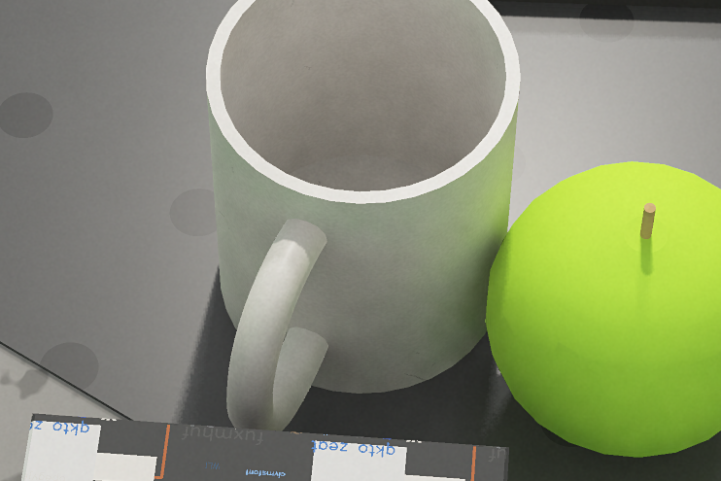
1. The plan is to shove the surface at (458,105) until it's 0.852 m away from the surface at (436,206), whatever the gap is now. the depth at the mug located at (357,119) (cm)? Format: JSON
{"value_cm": 67.4}
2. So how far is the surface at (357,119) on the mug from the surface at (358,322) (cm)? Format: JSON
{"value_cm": 6.5}
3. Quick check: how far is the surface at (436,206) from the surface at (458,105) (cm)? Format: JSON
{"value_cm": 6.2}
